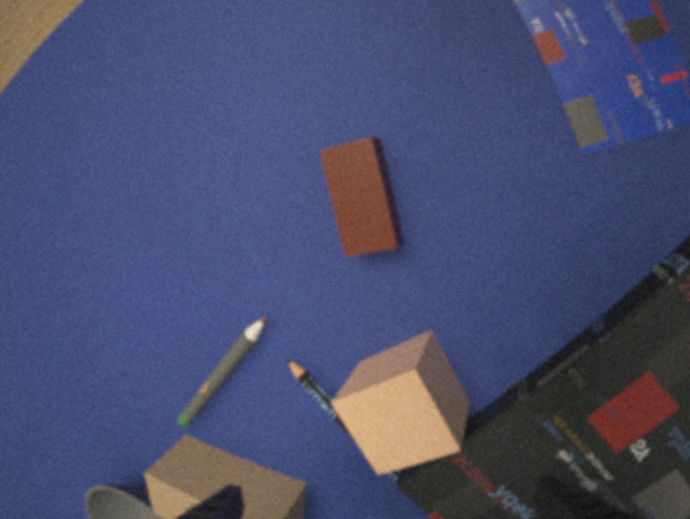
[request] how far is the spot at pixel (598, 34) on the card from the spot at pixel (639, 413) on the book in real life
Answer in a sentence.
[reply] Going straight from the spot at pixel (639, 413) on the book to the spot at pixel (598, 34) on the card covers 14.4 cm.
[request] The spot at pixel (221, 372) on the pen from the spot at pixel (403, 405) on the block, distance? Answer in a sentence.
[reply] Between the spot at pixel (221, 372) on the pen and the spot at pixel (403, 405) on the block, the distance is 10.5 cm.
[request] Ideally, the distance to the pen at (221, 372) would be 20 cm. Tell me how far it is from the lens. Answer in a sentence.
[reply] Relative to the camera, the pen at (221, 372) sits at a depth of 21 cm.
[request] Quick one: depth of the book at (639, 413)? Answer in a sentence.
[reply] The z-distance from the camera to the book at (639, 413) is 13.5 cm.
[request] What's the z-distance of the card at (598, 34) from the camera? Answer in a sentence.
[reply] Along the camera's viewing axis, the card at (598, 34) is 12.8 cm out.
